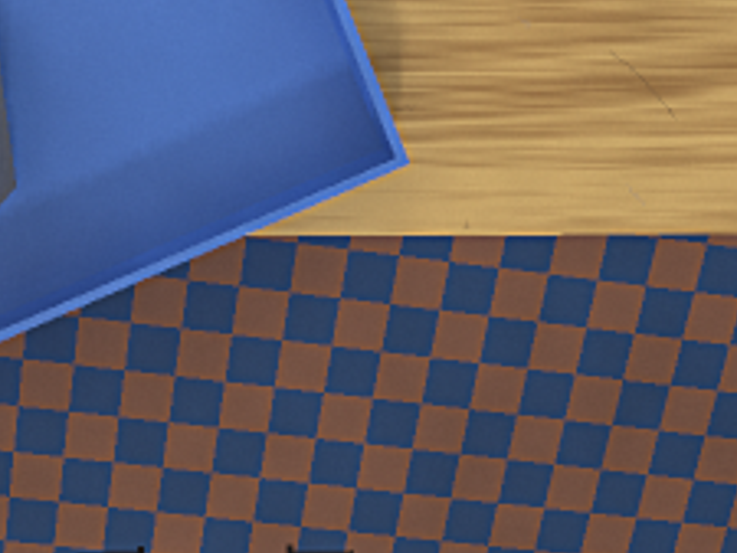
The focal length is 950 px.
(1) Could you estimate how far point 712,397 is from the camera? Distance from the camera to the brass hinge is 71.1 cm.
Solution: around 33.6 cm
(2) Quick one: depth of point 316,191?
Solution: around 27 cm
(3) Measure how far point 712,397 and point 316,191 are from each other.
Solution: around 15.5 cm
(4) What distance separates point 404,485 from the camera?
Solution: around 32.5 cm
